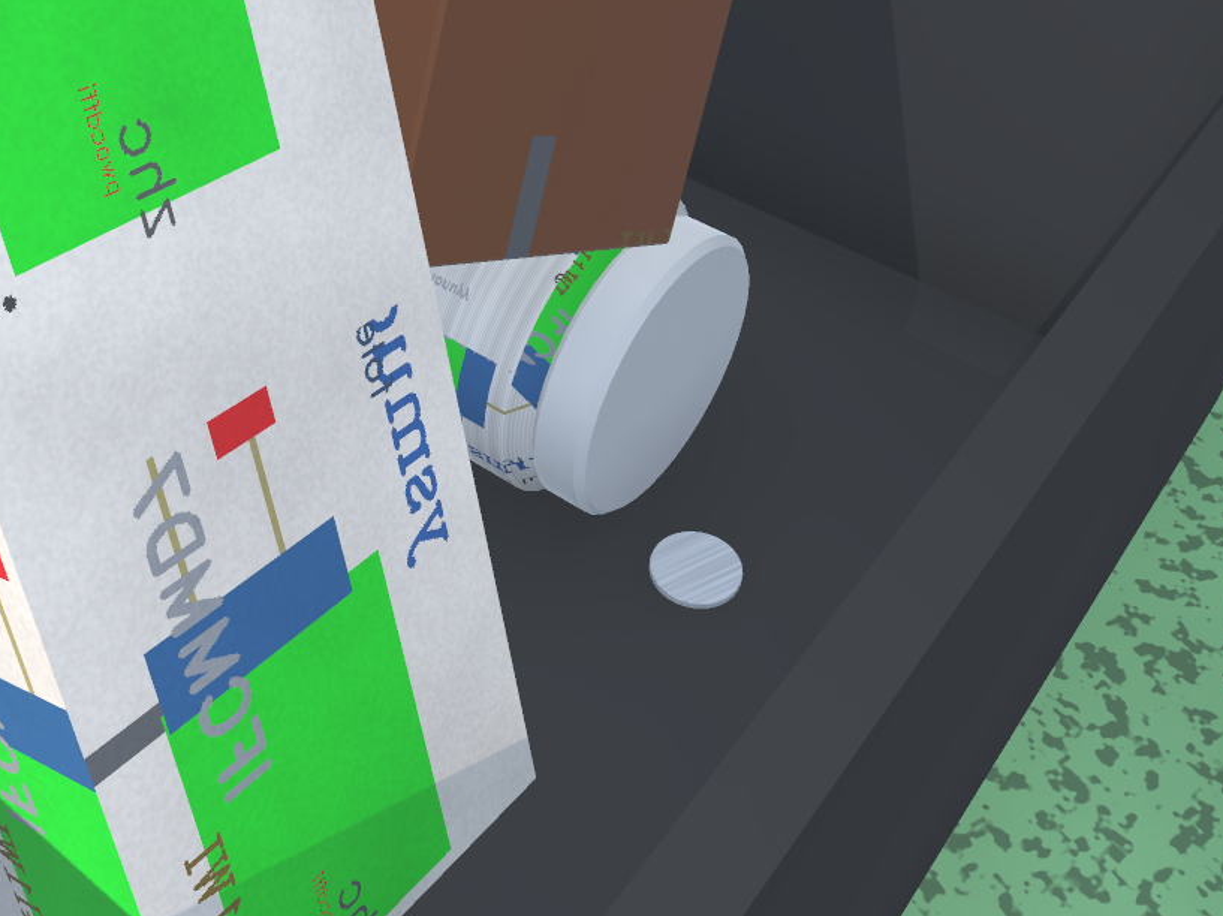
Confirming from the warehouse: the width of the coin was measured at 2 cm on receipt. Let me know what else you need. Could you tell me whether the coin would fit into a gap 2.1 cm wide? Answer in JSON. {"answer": true}
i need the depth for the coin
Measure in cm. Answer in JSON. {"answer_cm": 33.2}
